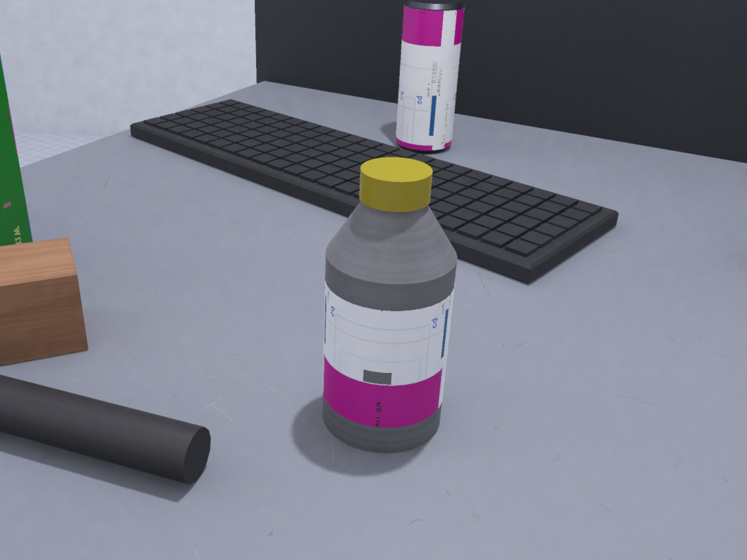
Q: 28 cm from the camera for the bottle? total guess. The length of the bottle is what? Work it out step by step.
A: Distance ≈ 34.8 cm
Edge pixels: (385, 453), (394, 156)
Apparent size = √((394 - 385)² + (453 - 156)²) = 297 px
Focal length ≈ 790 px
Physical size = distance · apparent size / focal length = 34.8 · 297 / 790 = 13.1 cm
